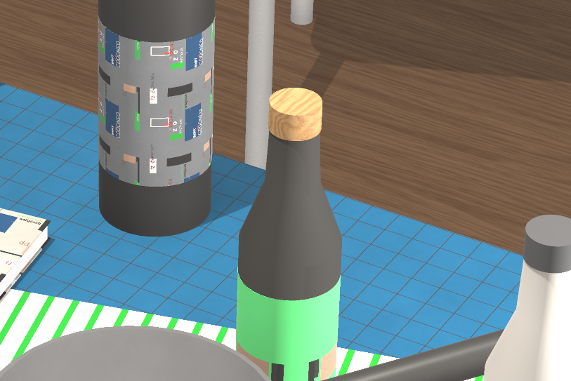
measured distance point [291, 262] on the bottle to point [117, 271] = 0.3 m
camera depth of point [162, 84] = 1.8 m
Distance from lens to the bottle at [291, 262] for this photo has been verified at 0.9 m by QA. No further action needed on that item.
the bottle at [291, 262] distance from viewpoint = 0.9 m
